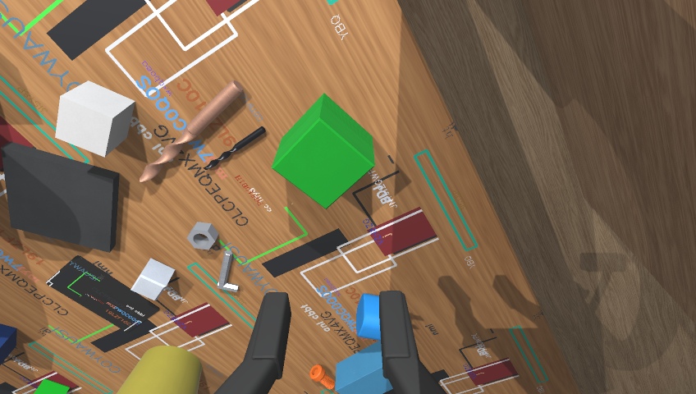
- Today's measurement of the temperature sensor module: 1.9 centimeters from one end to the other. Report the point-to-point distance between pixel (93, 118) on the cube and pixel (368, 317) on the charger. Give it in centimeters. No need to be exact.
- 24 centimeters.
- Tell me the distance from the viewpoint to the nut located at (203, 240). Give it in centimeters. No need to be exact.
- 32 centimeters.
